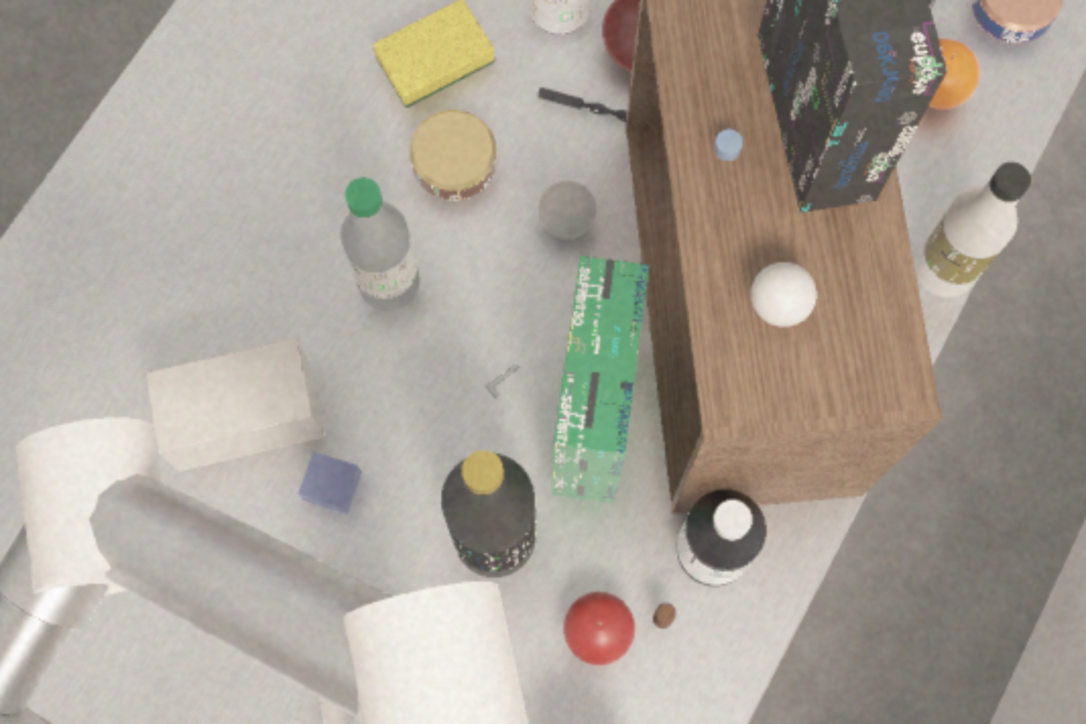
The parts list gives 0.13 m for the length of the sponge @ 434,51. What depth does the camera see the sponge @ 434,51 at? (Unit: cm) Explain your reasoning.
Real size = 13.0 cm (as stated)
Endpoints: (388, 76), (480, 28)
Size in pixels = √((480 − 388)² + (76 − 28)²) = 104 px
Focal length ≈ 1570 px
Distance = focal length × real size / size in pixels = 1570 × 13.0 / 104 = 196.2 cm
